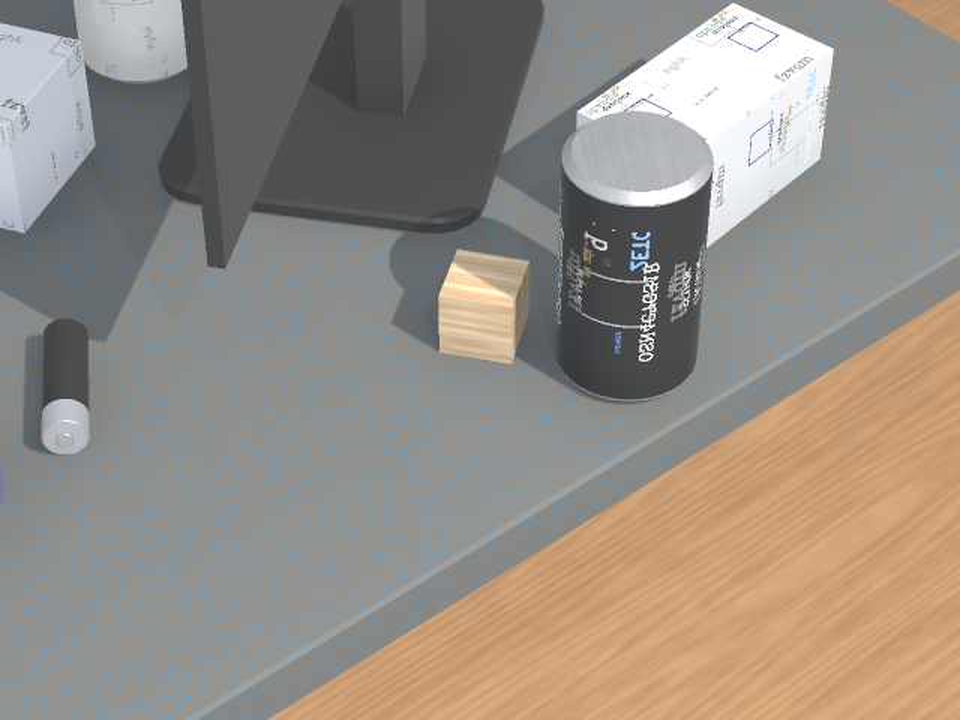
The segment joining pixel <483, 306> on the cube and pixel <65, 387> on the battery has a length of 193 millimeters.
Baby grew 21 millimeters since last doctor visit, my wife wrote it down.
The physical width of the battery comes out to 20 millimeters.
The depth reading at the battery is 1045 millimeters.
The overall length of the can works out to 133 millimeters.
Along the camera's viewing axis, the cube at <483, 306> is 1069 millimeters out.
